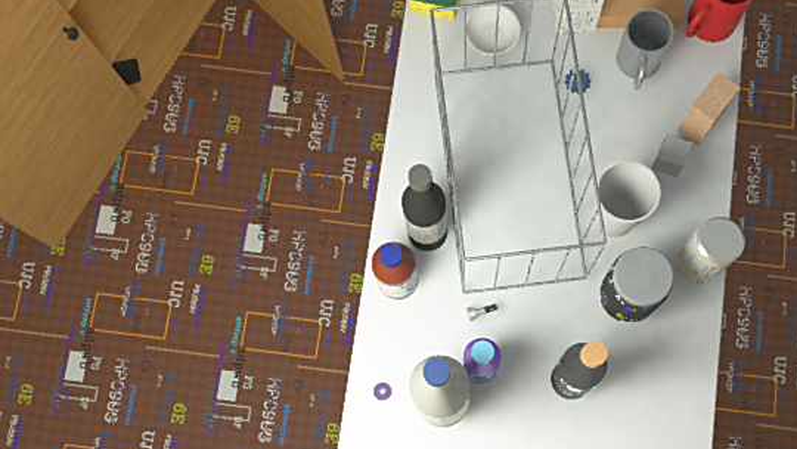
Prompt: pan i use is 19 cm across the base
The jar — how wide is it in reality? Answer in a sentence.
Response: The width across the jar works out to 8.3 cm.

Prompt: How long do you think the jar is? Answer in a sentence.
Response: The span of the jar along its longest direction is 11.7 cm.

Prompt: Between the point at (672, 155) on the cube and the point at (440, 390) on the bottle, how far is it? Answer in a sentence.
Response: As the crow flies, the point at (440, 390) on the bottle to the point at (672, 155) on the cube is 54.5 cm.

